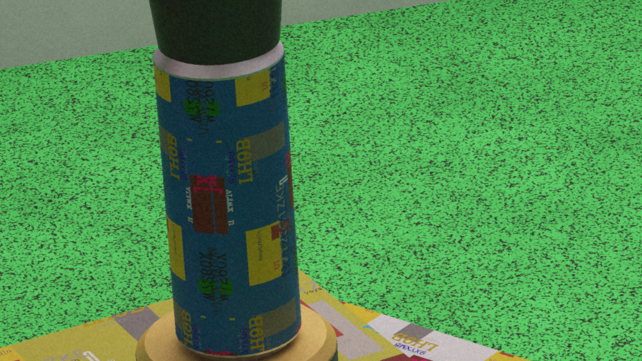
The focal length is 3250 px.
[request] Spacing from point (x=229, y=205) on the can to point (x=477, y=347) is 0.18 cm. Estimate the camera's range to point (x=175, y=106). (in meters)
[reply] Approx. 1.3 m.
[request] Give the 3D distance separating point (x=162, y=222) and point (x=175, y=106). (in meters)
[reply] Approx. 0.35 m.
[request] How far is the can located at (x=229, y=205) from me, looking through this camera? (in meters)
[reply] Approx. 1.31 m.
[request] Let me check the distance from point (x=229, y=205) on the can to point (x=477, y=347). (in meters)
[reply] 0.18 cm can't be right. It looks like about 0.18 m.
